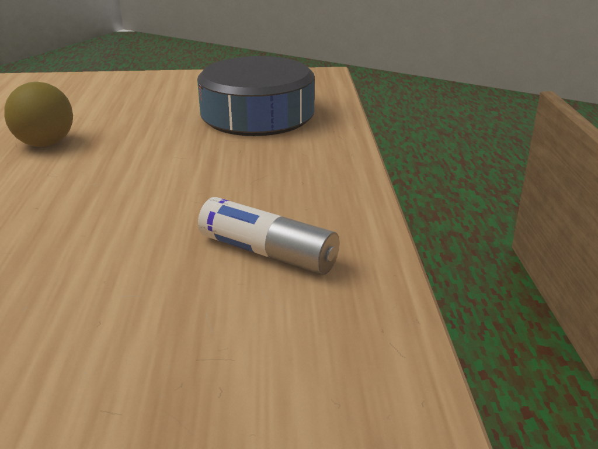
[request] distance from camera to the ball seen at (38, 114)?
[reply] ~41.8 centimeters
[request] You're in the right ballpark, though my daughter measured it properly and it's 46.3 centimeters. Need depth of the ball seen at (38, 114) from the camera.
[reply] 46.3 centimeters
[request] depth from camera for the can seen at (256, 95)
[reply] ~48.8 centimeters
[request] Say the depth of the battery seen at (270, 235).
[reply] ~34.2 centimeters
